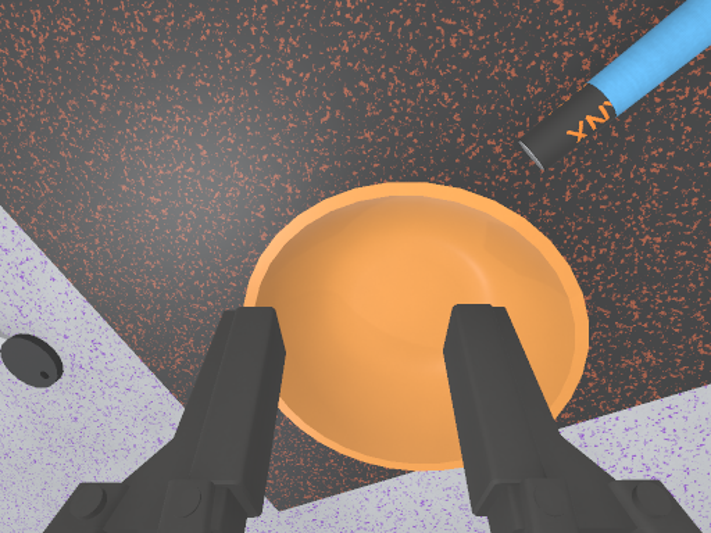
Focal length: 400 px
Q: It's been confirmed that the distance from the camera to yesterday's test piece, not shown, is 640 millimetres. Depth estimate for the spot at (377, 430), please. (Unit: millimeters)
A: 127
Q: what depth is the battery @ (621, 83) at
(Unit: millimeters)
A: 87
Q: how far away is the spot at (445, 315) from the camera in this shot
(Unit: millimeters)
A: 124
